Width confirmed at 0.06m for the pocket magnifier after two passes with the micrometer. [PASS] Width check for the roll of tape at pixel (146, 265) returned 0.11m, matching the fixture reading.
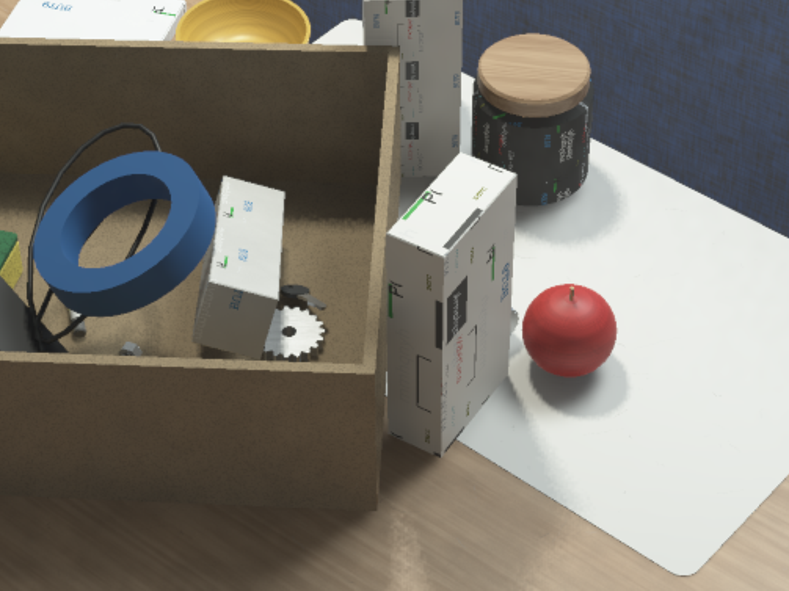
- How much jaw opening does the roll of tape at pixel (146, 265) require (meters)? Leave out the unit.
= 0.11
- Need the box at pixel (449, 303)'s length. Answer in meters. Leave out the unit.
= 0.19
